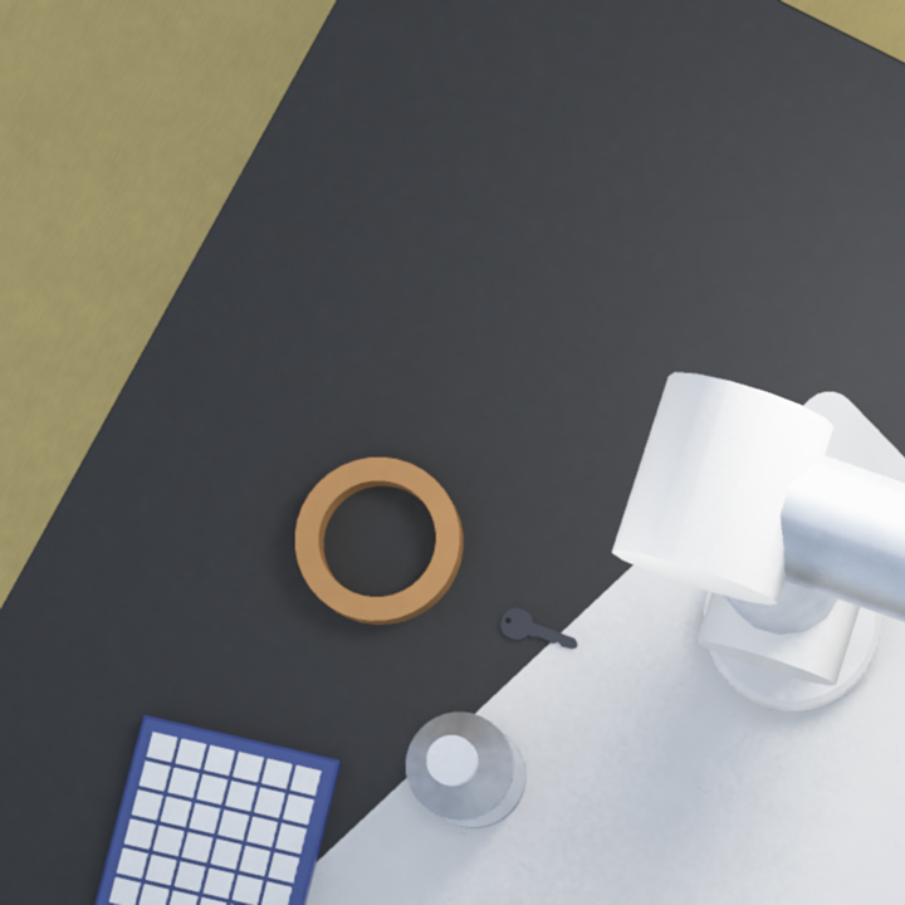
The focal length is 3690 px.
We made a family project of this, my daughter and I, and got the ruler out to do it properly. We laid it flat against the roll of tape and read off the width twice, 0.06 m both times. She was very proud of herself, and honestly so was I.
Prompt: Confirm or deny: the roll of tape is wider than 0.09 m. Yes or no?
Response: No.

